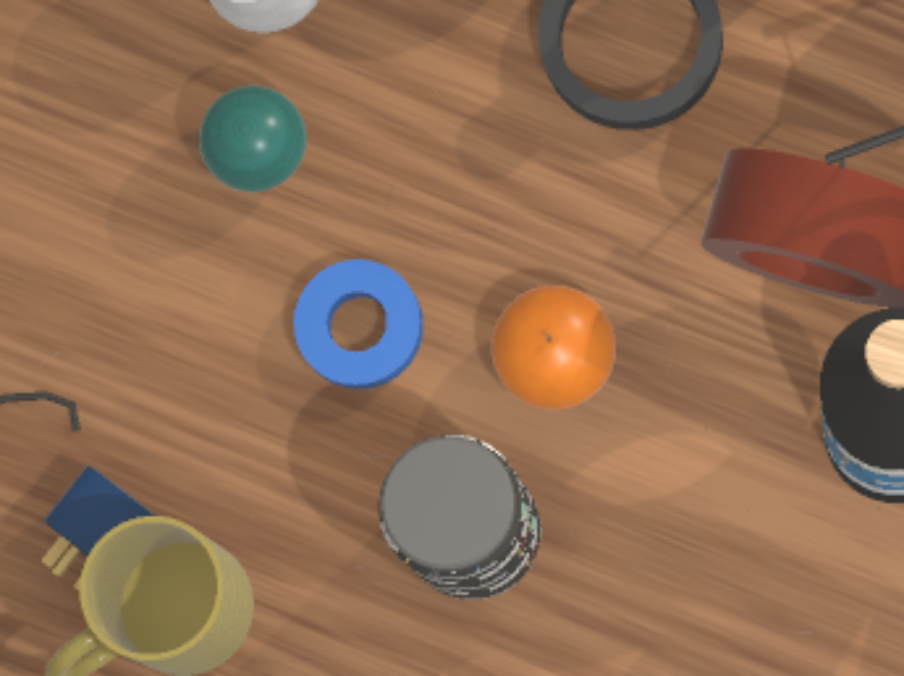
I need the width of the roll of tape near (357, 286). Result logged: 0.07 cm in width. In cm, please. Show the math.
0.07 cm can't be right, so I'll go by the picture.
Distance ≈ 234.5 cm
Edges: (313, 279), (402, 367)
Apparent size = √((402 − 313)² + (367 − 279)²) = 125 px
Focal length ≈ 4440 px
Actual size = distance × apparent size / focal length = 234.5 × 125 / 4440 = 6.6 cm
